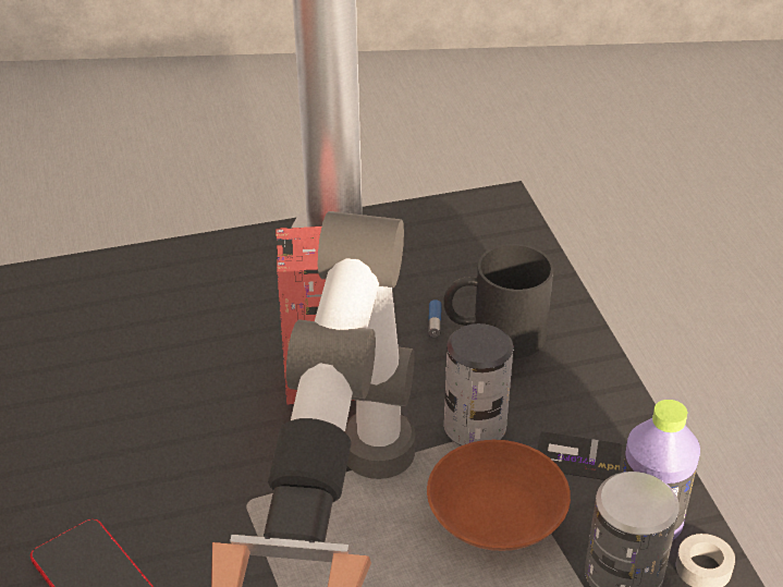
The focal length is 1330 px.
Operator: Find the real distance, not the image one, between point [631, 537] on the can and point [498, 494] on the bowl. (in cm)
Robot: Approx. 19.4 cm
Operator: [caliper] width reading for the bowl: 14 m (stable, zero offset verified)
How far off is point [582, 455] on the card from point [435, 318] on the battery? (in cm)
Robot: Approx. 24.9 cm
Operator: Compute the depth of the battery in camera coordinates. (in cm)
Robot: Approx. 151.1 cm
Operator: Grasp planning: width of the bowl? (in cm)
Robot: I think there's been a mix-up: it looks like 14 cm, not 14 m.
